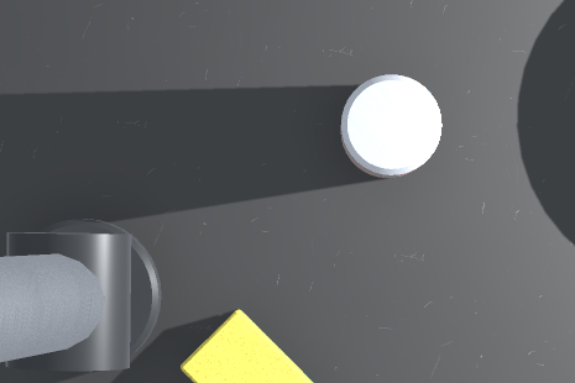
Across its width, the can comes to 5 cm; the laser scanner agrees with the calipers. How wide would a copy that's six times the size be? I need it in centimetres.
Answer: 30 cm.
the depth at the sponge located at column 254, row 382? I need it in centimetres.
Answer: 130 cm.
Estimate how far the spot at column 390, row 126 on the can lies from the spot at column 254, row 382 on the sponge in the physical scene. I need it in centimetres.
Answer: 17 cm.
